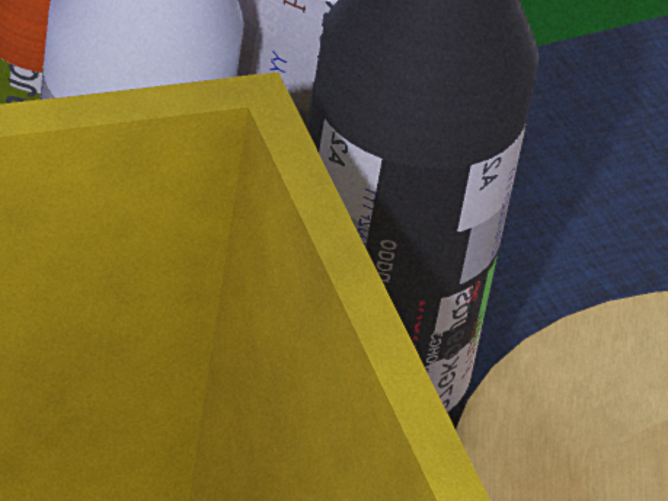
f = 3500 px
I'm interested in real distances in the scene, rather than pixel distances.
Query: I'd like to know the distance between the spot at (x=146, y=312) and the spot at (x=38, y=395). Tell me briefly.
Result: It comes to 0.042 meters.
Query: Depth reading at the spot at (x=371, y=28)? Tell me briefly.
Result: The depth is 1.043 meters.
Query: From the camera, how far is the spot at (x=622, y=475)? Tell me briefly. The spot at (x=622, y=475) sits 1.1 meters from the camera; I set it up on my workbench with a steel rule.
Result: I'll go with the given 1.1 meters.
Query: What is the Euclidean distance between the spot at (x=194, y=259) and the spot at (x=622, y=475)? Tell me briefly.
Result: I get 0.183 meters.
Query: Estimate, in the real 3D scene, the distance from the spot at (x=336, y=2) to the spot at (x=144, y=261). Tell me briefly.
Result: 0.101 meters
